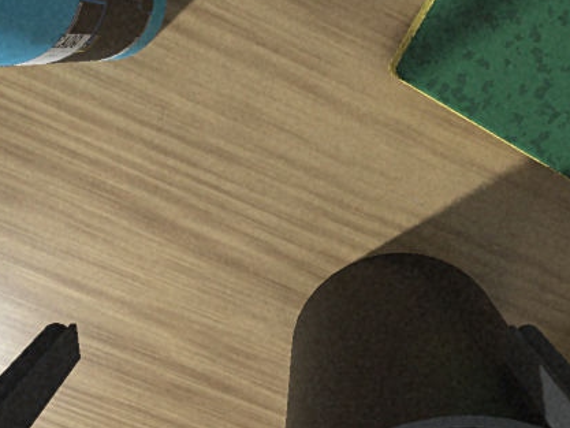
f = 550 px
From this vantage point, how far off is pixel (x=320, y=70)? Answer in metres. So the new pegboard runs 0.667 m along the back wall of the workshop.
0.192
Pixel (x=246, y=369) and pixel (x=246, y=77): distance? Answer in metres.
0.116
